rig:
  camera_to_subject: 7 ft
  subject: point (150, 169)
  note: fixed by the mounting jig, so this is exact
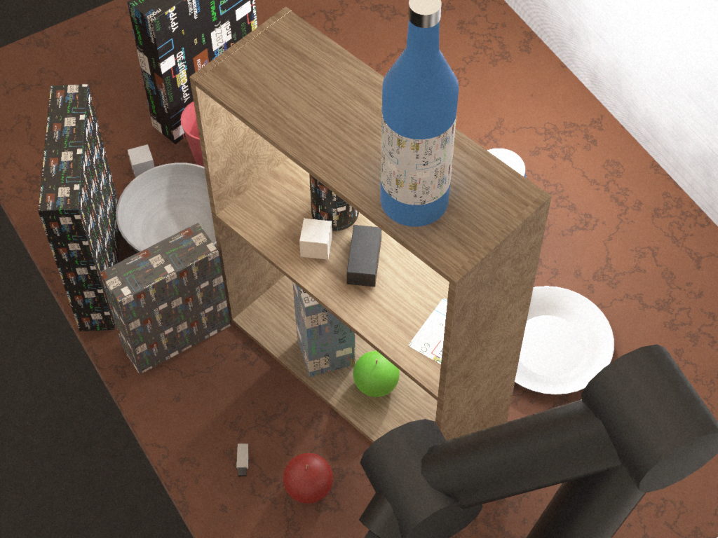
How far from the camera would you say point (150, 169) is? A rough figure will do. 7 ft
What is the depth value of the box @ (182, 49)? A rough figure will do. 7 ft
